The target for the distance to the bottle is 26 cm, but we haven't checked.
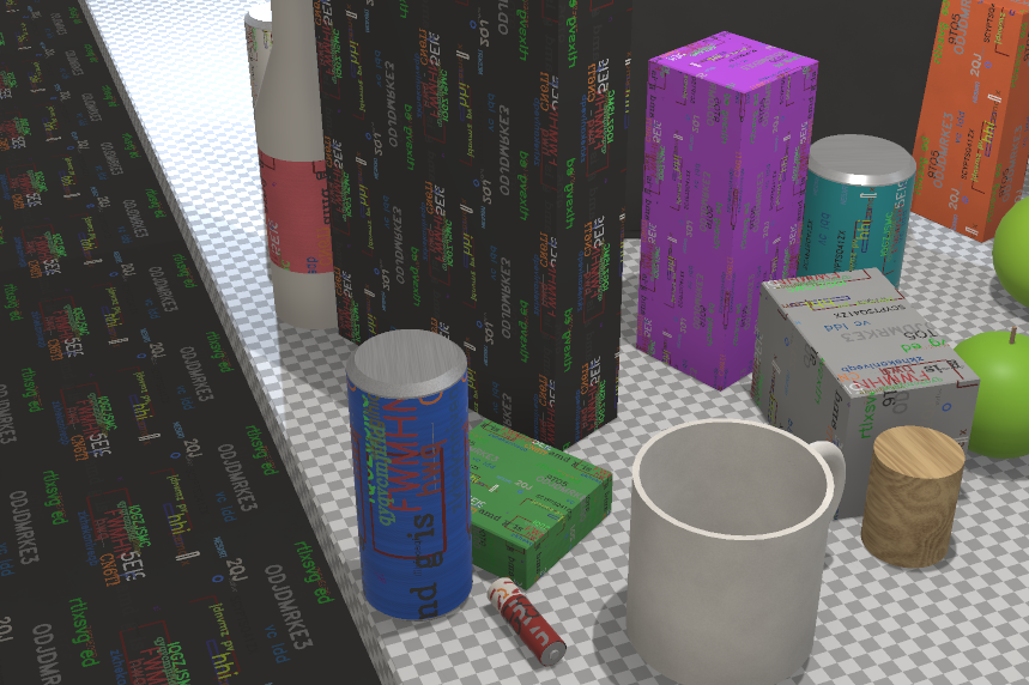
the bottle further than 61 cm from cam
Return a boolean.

true

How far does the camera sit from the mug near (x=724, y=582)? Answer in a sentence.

The mug near (x=724, y=582) sits about 62 cm away.

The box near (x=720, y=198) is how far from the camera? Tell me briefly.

Approximately 80 cm.

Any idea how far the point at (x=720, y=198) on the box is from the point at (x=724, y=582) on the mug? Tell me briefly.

About 25 cm, straight-line.

